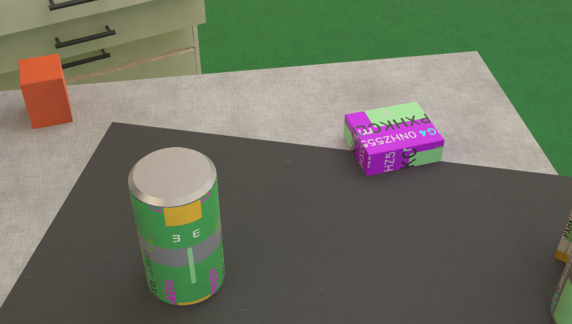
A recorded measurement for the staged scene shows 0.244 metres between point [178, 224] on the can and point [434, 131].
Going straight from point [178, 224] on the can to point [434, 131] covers 0.244 metres.
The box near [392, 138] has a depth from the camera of 0.559 metres.
